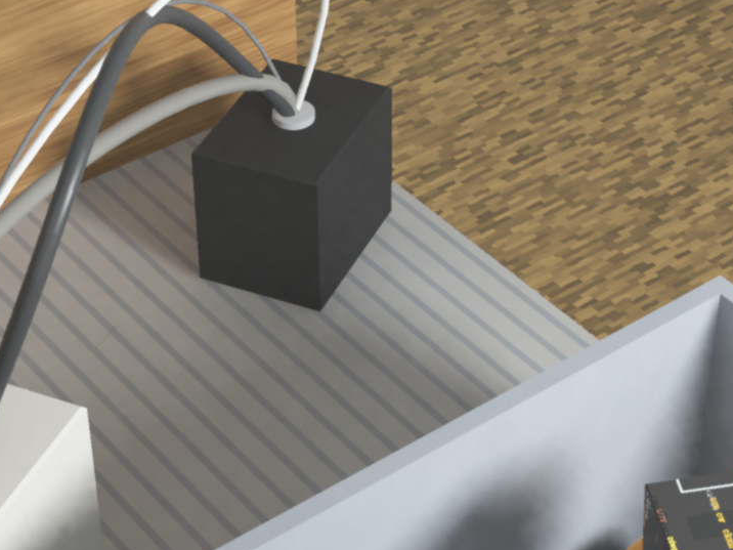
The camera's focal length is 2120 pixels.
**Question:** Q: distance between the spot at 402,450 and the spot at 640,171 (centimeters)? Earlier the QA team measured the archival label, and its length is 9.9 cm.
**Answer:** ~206.8 cm

